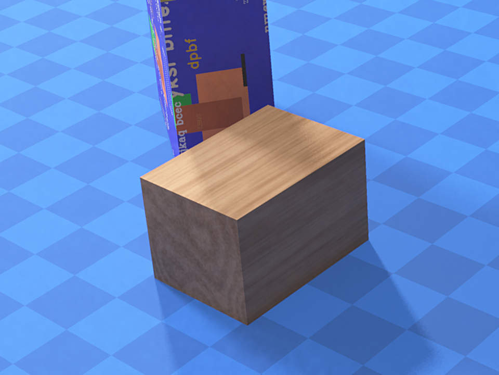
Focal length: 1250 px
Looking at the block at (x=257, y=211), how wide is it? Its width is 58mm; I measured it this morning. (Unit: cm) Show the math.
True size ≈ 5.8 cm (your figure)
No estimate is needed, so the answer is 5.8 cm.
